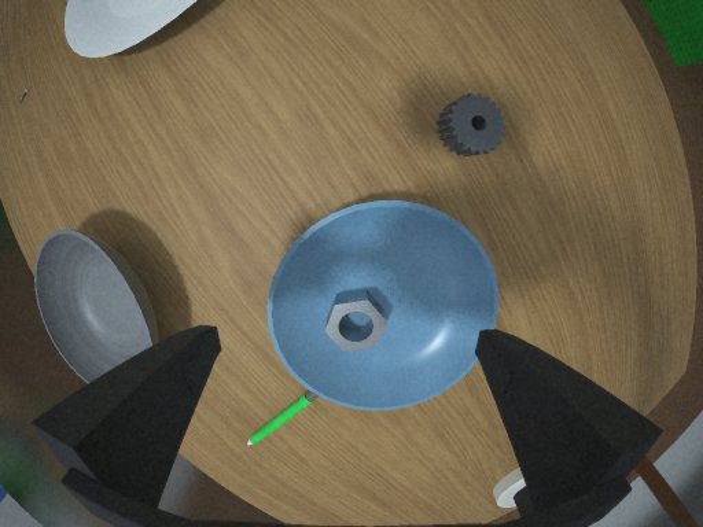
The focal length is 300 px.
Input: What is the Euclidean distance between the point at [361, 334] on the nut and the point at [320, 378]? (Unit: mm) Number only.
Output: 41
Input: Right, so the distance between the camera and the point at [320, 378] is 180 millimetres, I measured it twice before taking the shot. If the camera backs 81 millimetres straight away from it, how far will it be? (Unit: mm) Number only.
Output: 261
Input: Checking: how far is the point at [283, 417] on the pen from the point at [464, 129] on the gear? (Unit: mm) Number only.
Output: 227
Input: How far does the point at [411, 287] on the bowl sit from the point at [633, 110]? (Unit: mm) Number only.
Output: 242
